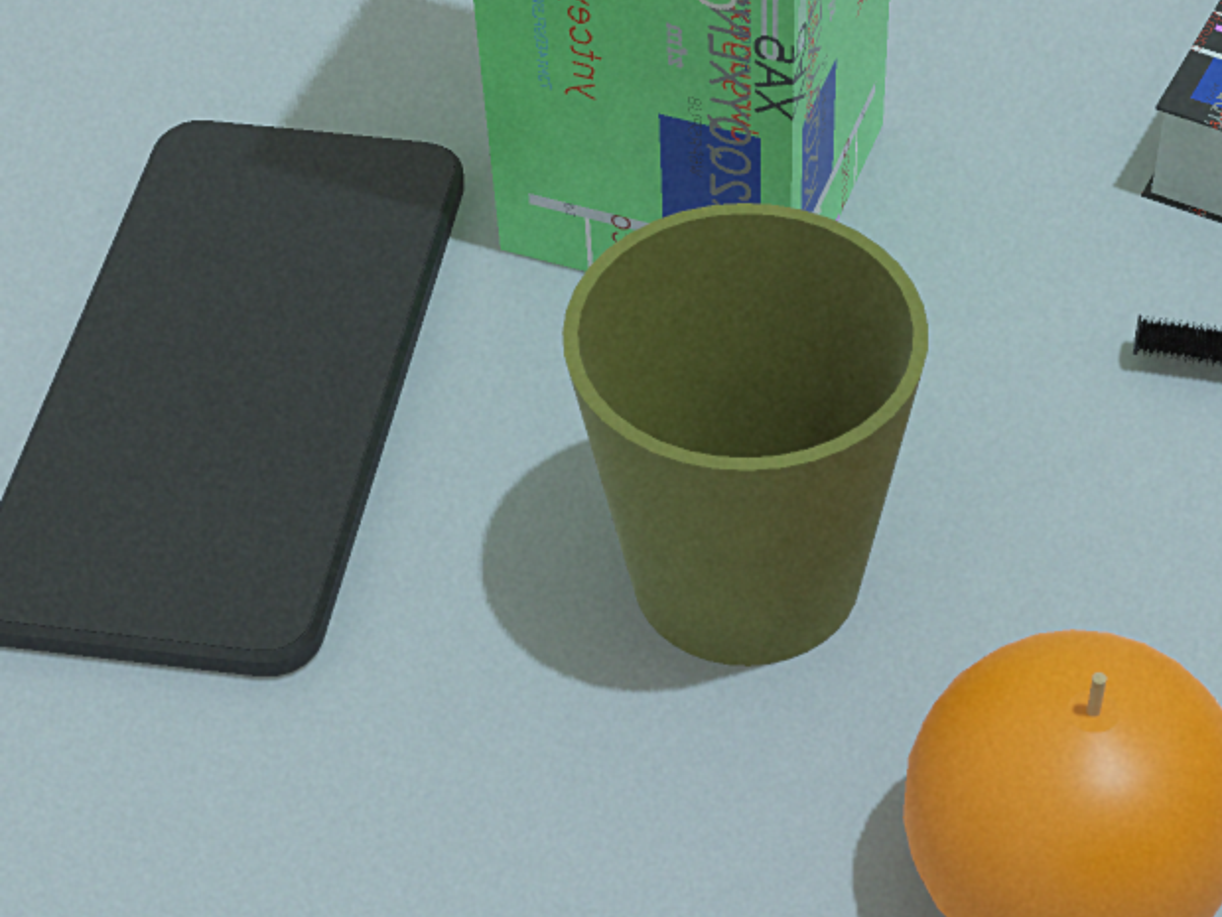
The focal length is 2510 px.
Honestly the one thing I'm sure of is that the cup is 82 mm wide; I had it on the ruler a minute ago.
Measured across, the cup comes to 82 mm.
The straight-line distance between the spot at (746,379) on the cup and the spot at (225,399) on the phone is 152 mm.
